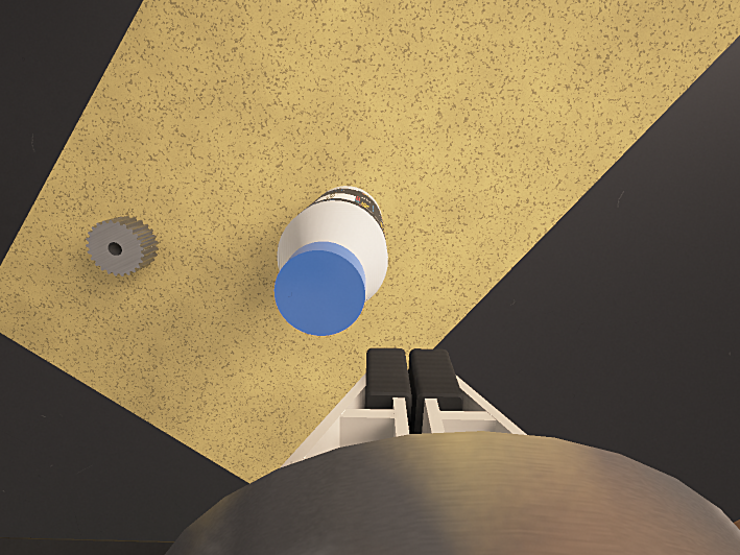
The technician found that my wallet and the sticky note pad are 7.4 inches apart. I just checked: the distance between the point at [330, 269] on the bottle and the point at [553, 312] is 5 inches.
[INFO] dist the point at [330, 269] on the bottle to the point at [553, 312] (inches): 5
